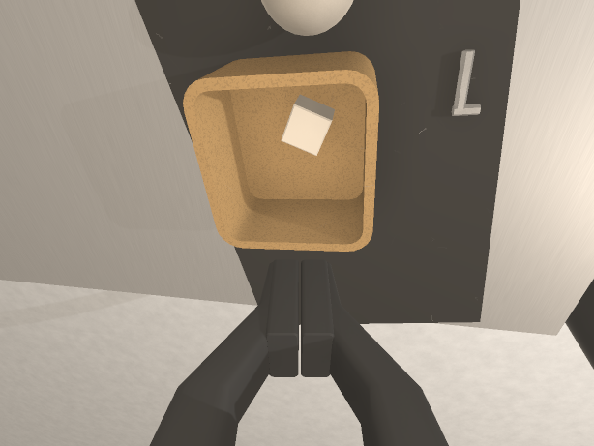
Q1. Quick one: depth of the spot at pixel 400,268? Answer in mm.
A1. 338 mm

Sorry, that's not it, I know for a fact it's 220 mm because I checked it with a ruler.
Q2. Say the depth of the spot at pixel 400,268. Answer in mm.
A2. 220 mm

